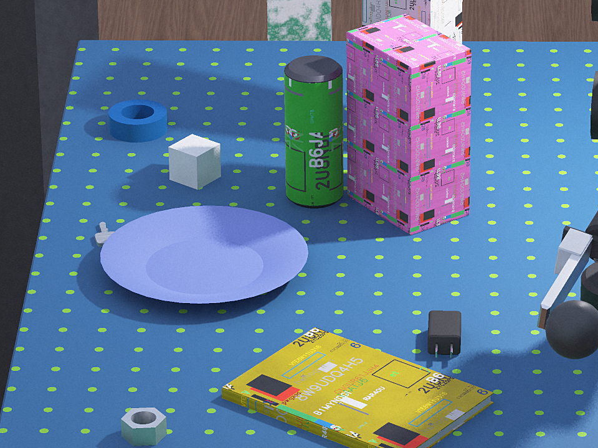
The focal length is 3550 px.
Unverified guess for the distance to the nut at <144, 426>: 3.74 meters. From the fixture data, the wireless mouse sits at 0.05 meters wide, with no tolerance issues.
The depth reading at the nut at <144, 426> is 2.88 meters.
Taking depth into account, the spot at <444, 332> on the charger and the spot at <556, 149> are 0.4 meters apart.
